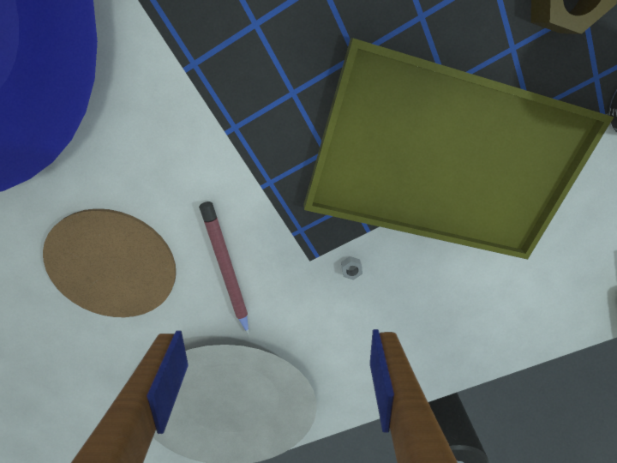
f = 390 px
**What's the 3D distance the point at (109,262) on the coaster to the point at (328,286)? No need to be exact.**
18 centimetres

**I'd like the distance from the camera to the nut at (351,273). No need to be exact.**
32 centimetres

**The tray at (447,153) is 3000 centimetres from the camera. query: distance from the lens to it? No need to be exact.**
That 3000 centimetres doesn't fit this picture. I'd estimate 28 centimetres.

